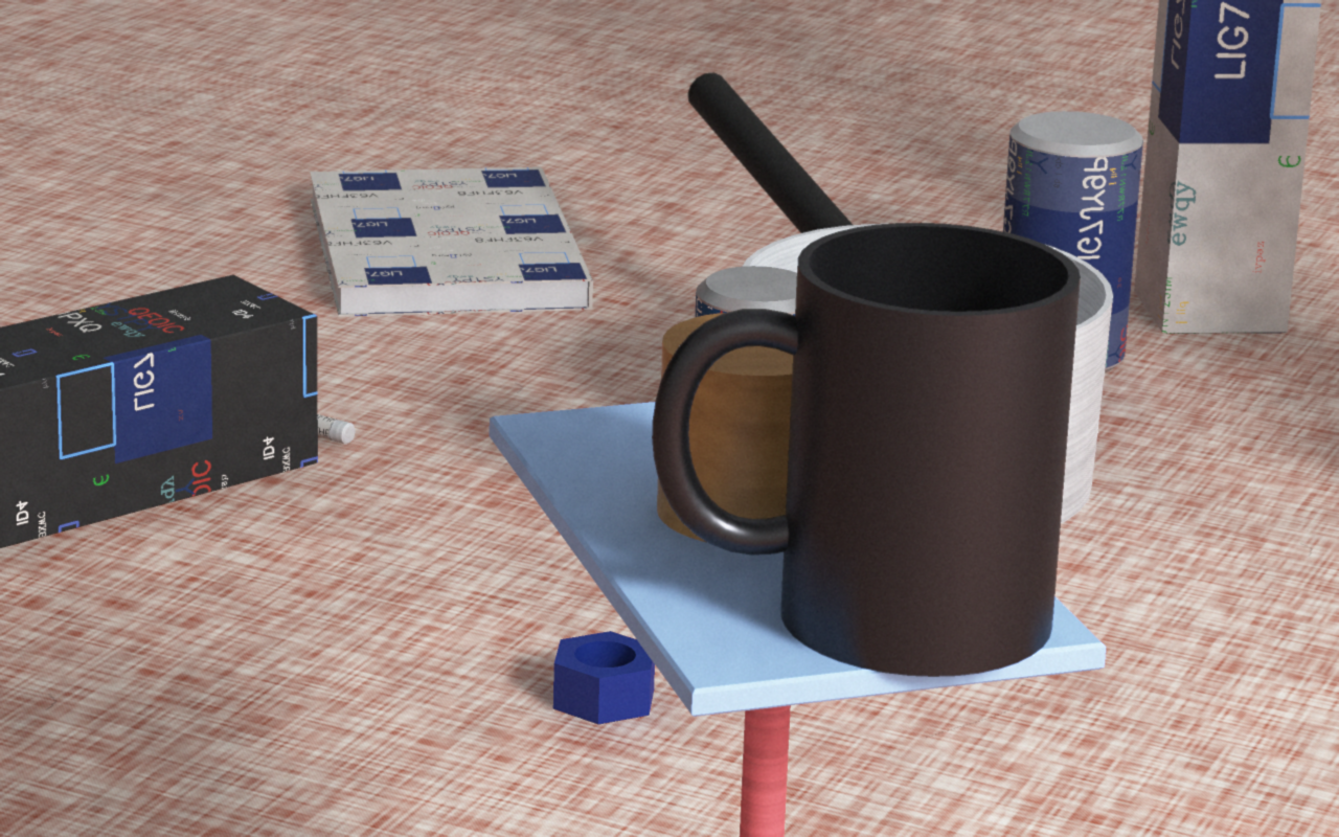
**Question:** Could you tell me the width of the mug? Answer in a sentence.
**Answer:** The span of the mug from edge to edge is 108 mm.

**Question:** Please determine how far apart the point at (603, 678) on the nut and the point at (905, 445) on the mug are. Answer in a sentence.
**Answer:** The 3D distance between the point at (603, 678) on the nut and the point at (905, 445) on the mug comes to 500 mm.

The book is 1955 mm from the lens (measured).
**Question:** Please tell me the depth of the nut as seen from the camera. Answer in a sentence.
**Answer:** The distance from the camera to the nut is 1439 mm.

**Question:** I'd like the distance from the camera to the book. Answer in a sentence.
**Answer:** The distance between the lens and the book is 1955 mm.

